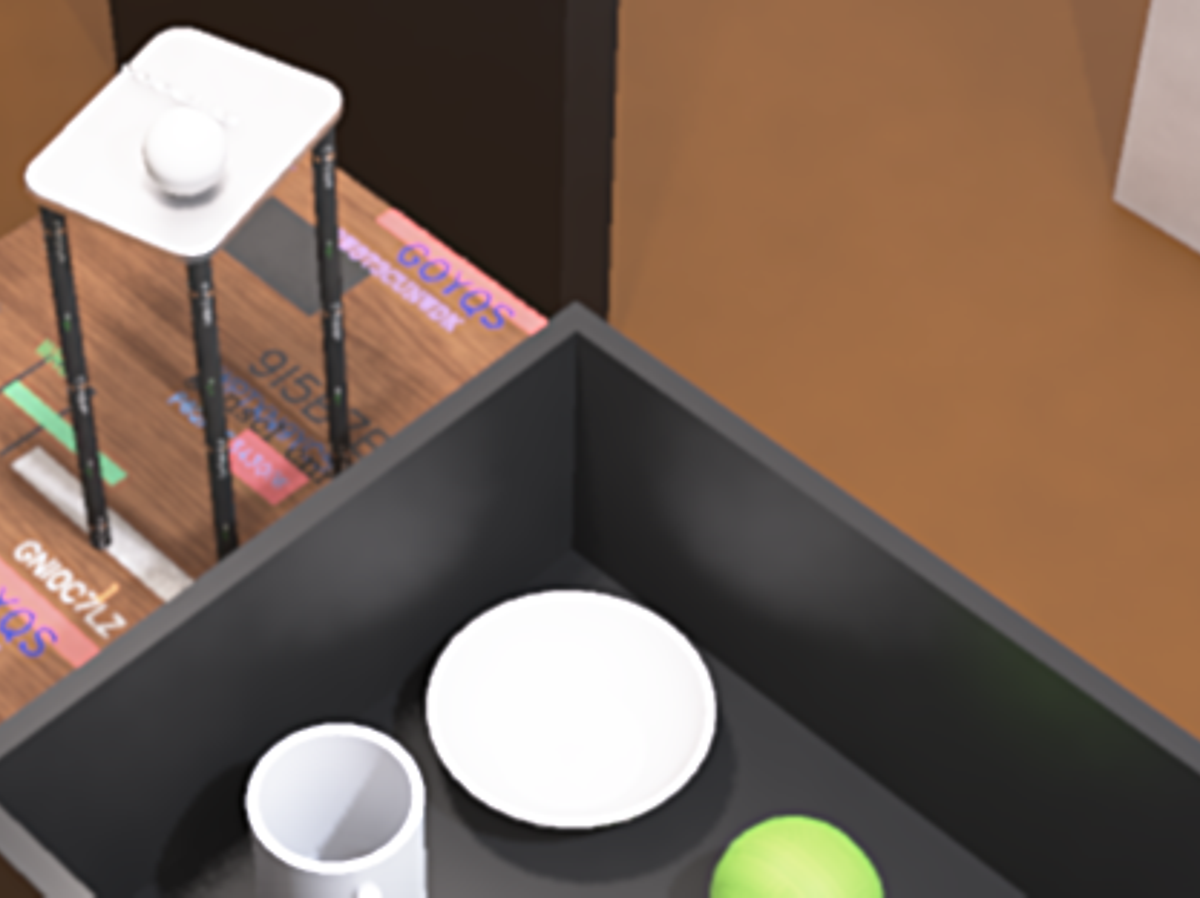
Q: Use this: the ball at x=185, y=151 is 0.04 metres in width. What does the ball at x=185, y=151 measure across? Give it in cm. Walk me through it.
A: Actual size = 4.0 cm (given)
No estimate is needed, so the answer is 4.0 cm.
